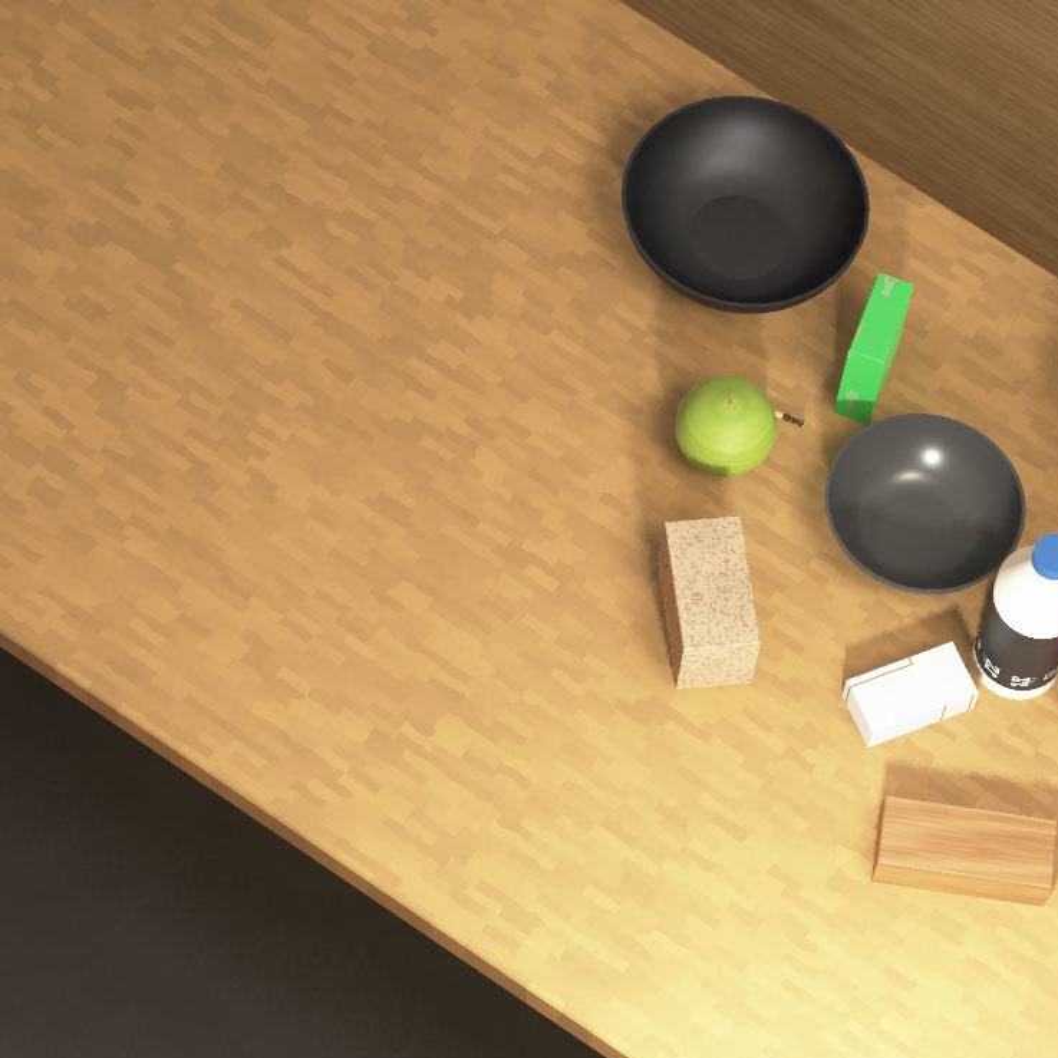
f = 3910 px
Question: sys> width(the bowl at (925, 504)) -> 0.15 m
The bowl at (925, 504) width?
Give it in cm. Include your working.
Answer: Physical size = 15.0 cm (your figure)
So the width is 15.0 cm.
